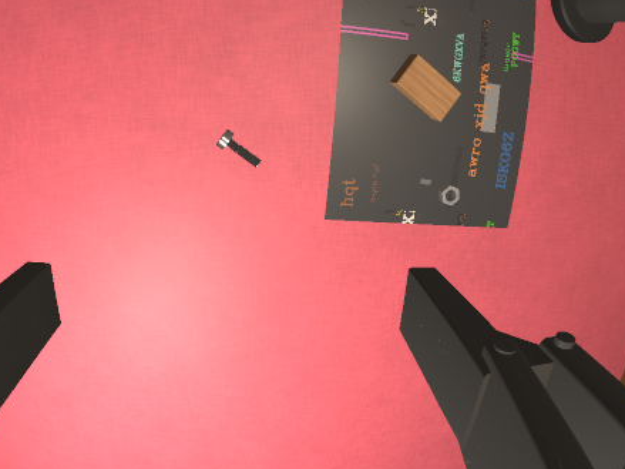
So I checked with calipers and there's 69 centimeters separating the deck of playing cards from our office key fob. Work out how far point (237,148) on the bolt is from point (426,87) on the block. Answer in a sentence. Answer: The Euclidean distance from point (237,148) on the bolt to point (426,87) on the block measures 18.8 centimeters.
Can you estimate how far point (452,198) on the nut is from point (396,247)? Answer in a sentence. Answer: The segment joining point (452,198) on the nut and point (396,247) has a length of 7.9 centimeters.
